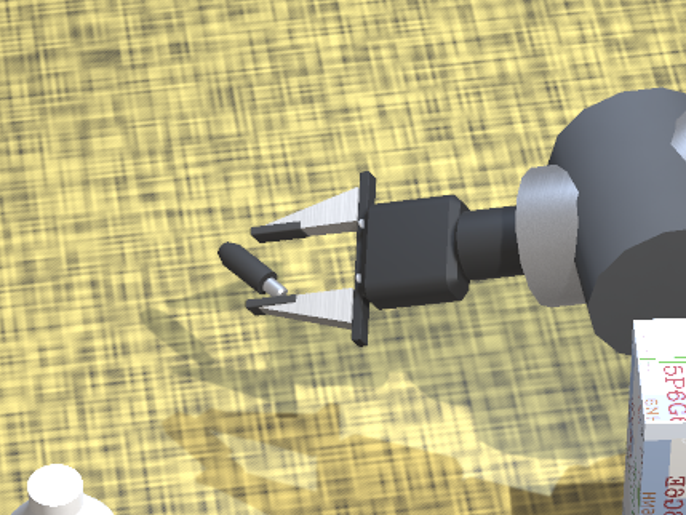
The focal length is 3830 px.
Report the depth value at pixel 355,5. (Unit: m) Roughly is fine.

The distance from the camera to pixel 355,5 is 2.6 m.

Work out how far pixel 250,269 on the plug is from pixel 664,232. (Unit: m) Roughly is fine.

A straight line from pixel 250,269 on the plug to pixel 664,232 would be 0.3 m long.

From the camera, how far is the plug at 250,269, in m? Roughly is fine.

In camera coordinates, the plug at 250,269 has a depth of 2.2 m.

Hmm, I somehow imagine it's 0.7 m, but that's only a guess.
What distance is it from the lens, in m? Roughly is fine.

The depth of the plug at 250,269 is 2.2 m.

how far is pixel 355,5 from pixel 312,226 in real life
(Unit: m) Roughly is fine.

Taking depth into account, pixel 312,226 and pixel 355,5 are 0.4 m apart.

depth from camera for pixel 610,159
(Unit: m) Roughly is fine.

Pixel 610,159 sits 2.1 m from the camera.

